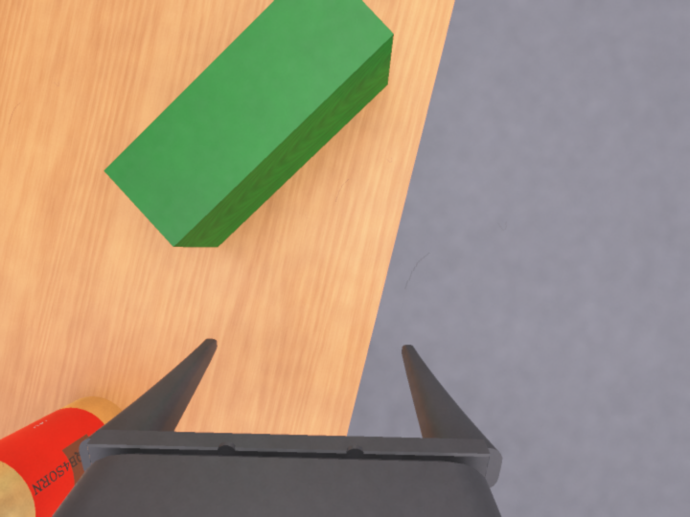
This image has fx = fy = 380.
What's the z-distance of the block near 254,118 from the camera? 6 inches.
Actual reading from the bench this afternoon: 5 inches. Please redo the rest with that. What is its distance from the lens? 5 inches.
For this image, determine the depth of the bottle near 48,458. 5.2 inches.
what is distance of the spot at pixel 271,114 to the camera 5 inches.
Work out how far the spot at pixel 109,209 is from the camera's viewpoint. 6.7 inches.
